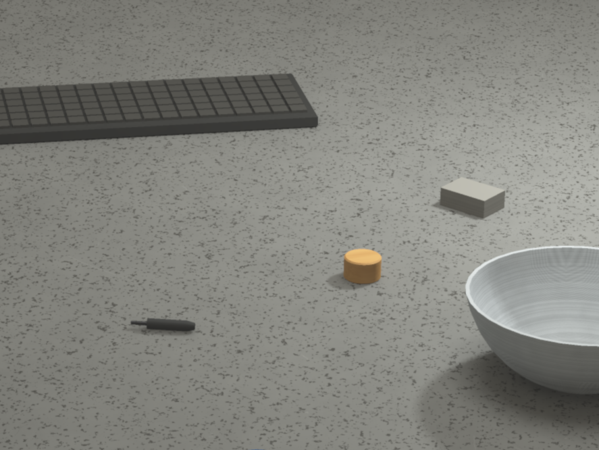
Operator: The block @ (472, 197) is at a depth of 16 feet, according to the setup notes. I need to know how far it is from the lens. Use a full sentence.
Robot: The distance between the lens and the block @ (472, 197) is 16 feet.
